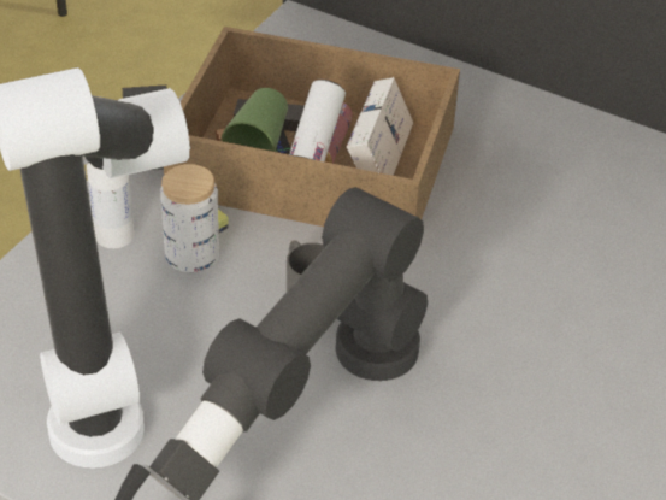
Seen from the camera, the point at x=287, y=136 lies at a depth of 7.8ft.
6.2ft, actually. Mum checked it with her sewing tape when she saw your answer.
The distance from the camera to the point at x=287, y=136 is 6.2ft.
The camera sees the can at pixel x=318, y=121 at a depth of 5.7ft.
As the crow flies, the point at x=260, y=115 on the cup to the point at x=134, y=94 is 0.5ft.
